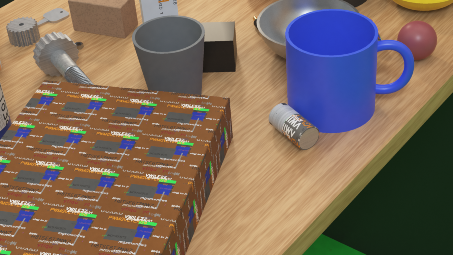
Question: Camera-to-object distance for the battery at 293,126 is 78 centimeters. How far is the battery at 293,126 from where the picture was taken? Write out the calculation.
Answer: Depth = 78.0 cm (given)
So the depth is 78.0 cm.
